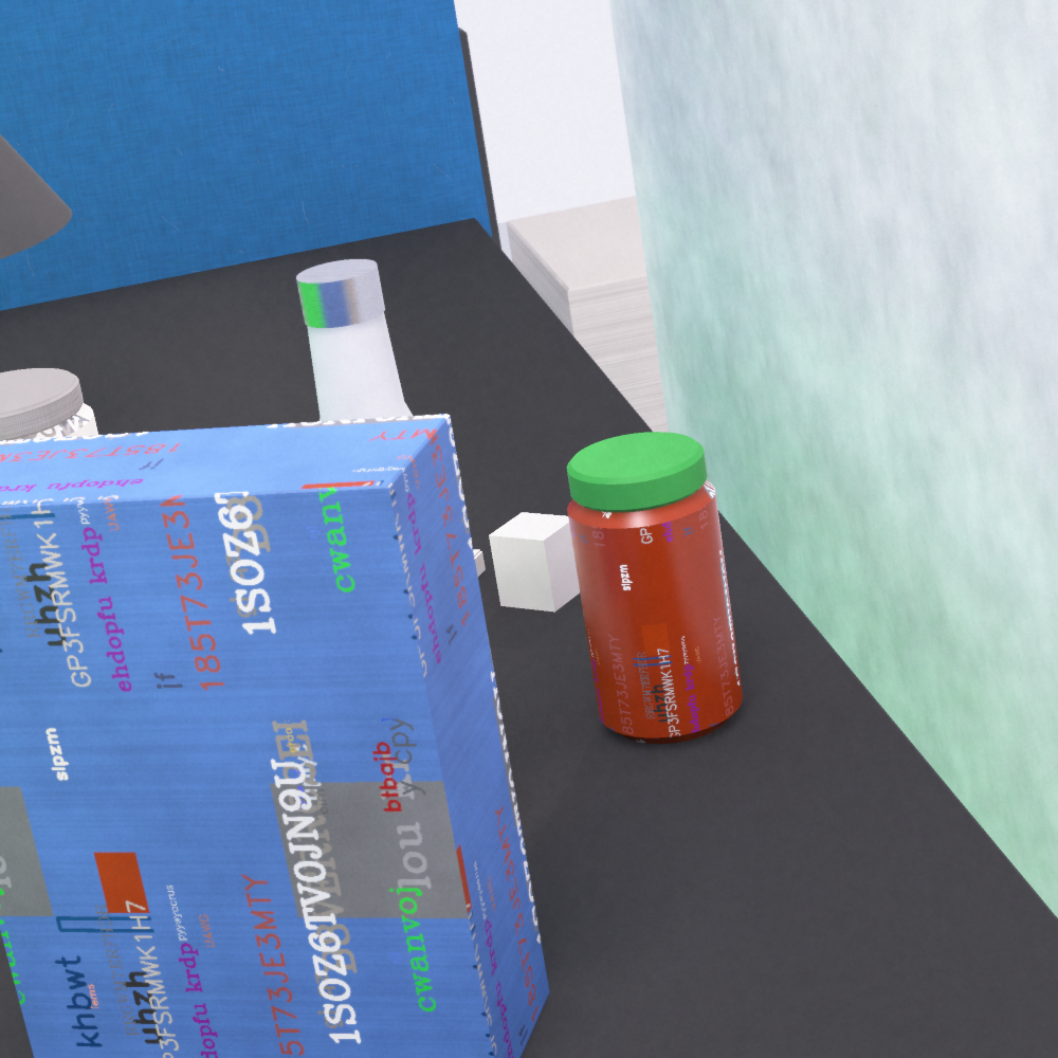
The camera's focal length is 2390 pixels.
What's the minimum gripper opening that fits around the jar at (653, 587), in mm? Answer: Approx. 60mm.
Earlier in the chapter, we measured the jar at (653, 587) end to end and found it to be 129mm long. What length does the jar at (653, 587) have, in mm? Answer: 129mm.
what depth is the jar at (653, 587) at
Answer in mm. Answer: Approx. 964mm.
